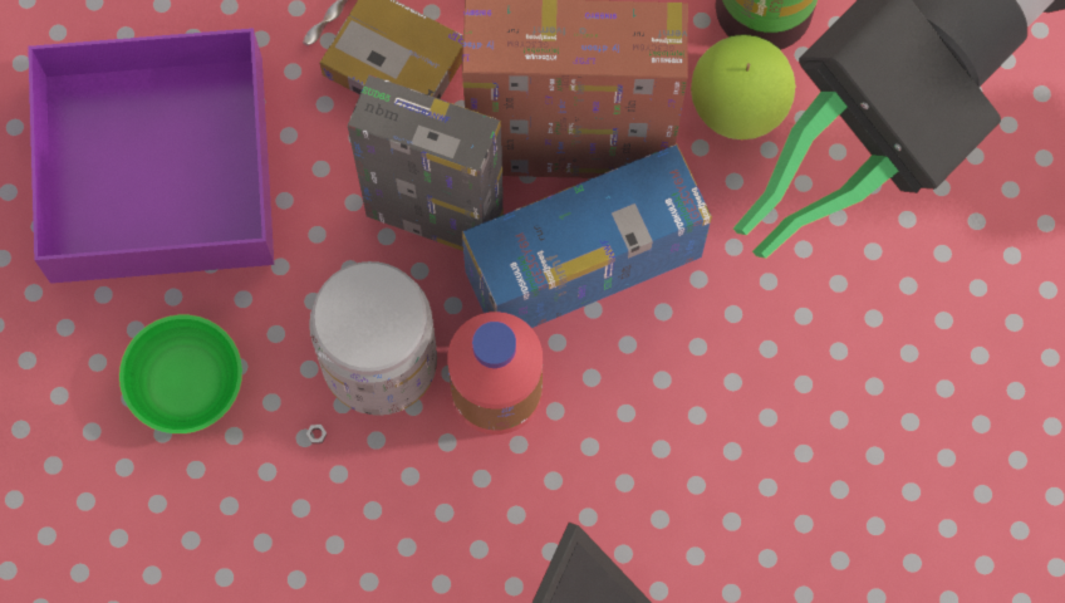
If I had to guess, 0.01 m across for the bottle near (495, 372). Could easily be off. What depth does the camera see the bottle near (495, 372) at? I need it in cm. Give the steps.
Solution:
Real size ≈ 6.5 cm
Endpoints: (448, 373), (541, 373)
Size in the image = 541 - 448 = 93 px
Focal length ≈ 2330 px
Depth = focal length × real size / size in the image = 2330 × 6.5 / 93 = 162.8 cm
